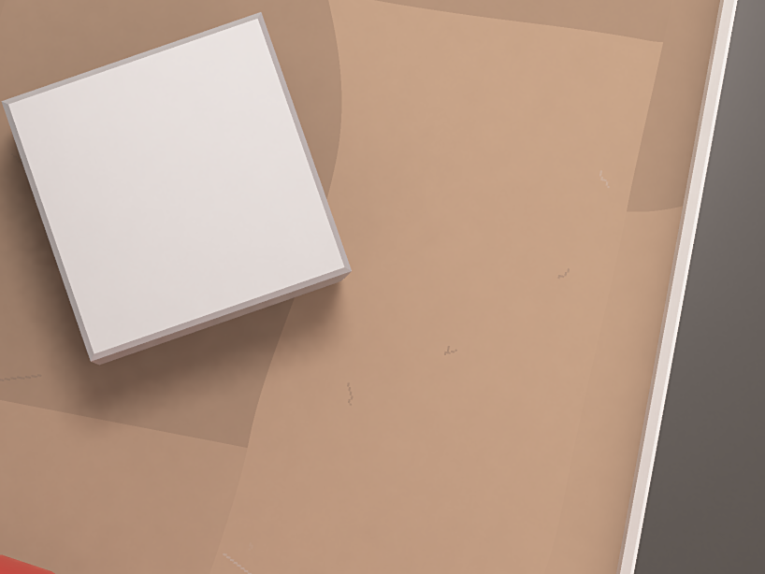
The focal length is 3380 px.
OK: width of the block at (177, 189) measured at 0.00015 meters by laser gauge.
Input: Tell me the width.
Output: That 0.00015 meters doesn't fit this picture. I'd estimate 0.043 meters.
